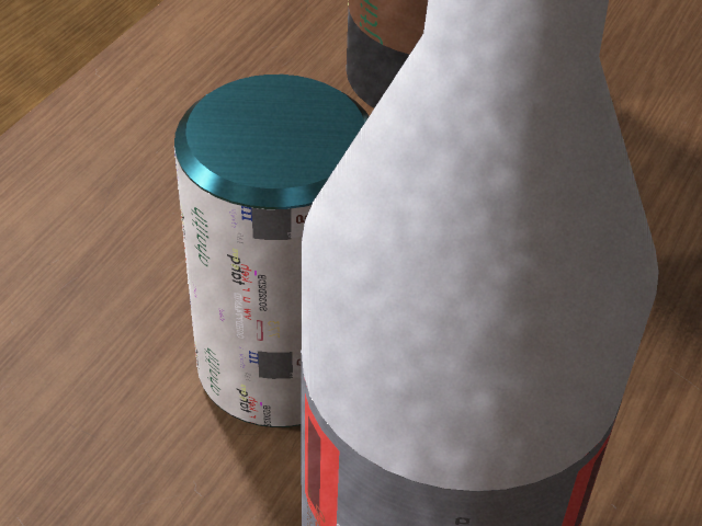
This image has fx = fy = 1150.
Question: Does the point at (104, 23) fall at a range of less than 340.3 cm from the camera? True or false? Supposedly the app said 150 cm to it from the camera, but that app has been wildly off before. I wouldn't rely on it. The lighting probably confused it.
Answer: True

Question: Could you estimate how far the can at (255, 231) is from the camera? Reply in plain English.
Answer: The camera is separated from the can at (255, 231) by 36 cm.

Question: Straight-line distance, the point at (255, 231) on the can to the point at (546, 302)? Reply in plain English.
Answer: The segment joining the point at (255, 231) on the can and the point at (546, 302) has a length of 16.1 cm.

